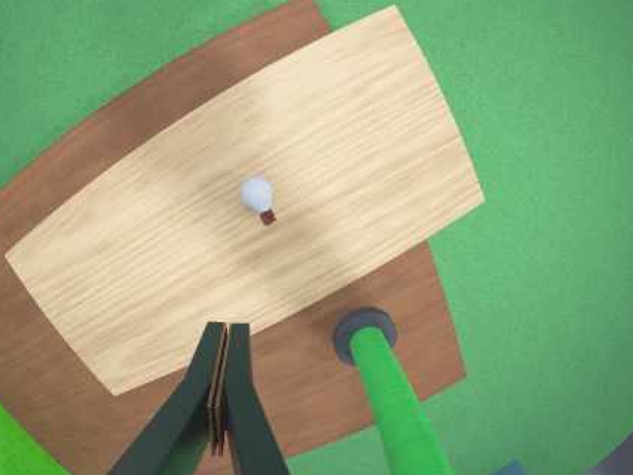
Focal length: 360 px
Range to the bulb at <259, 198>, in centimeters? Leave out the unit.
37.9
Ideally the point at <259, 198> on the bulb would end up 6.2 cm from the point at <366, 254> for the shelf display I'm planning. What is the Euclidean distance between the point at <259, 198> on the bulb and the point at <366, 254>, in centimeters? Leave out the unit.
16.1
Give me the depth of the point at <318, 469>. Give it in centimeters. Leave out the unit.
175.6
